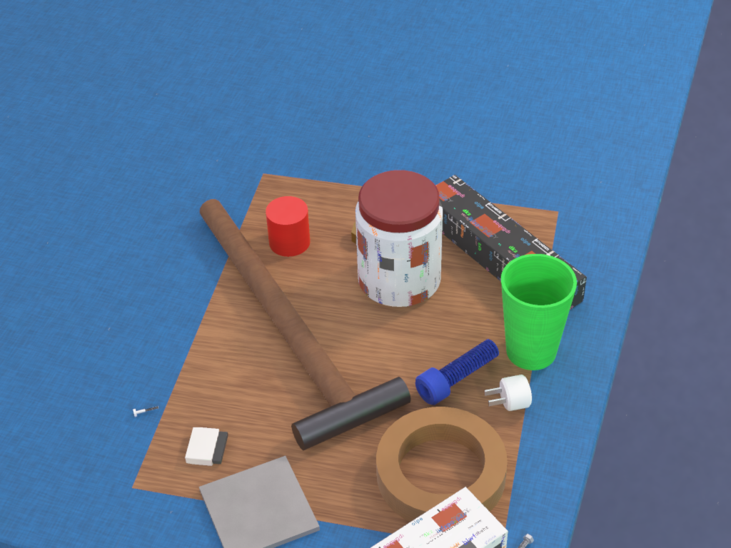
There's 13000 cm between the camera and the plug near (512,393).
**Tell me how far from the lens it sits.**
I think there's been a mix-up: it looks like 116.1 cm, not 13000 cm.

